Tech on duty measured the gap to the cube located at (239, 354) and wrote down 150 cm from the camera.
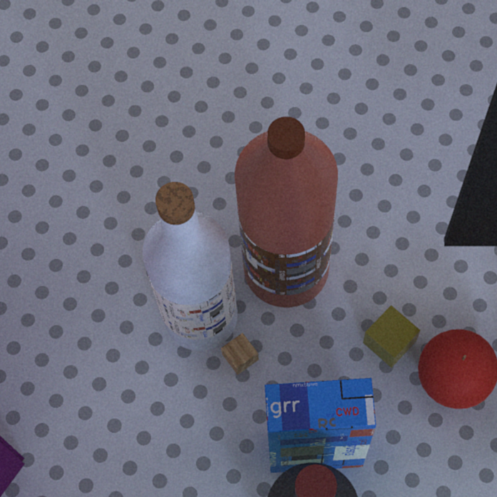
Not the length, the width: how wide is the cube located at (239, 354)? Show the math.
Distance ≈ 150.0 cm, as given
Endpoints: (228, 361), (251, 345)
Apparent size = √((251 − 228)² + (361 − 345)²) = 28 px
Focal length ≈ 1210 px
True size = distance × apparent size / focal length = 150.0 × 28 / 1210 = 3.5 cm
